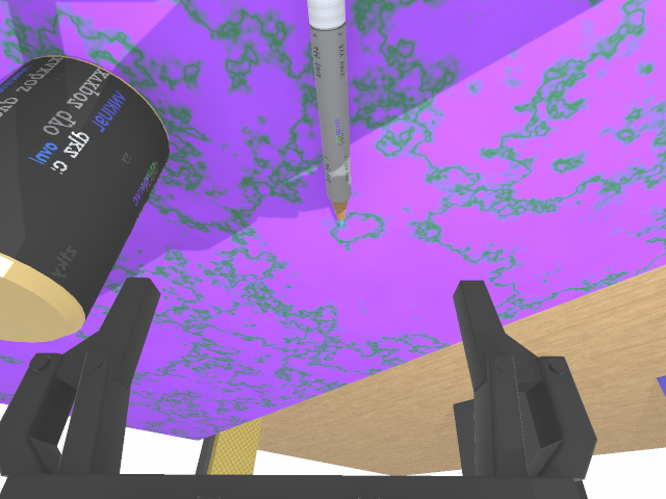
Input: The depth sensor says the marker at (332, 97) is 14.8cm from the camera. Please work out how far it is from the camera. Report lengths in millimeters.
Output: 148
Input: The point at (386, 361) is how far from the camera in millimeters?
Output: 385
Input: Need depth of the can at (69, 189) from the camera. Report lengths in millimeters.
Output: 124
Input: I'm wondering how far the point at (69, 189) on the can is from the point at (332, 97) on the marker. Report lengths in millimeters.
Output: 99
